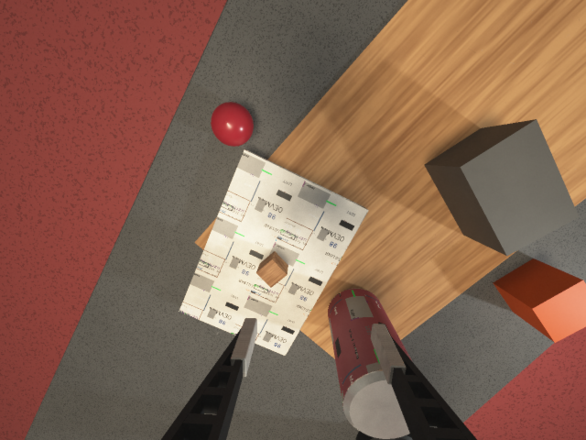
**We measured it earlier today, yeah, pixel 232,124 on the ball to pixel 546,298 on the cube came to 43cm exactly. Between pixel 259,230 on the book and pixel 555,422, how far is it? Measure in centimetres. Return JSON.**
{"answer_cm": 229.8}

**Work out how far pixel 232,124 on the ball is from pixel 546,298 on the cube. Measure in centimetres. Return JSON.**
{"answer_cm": 43}

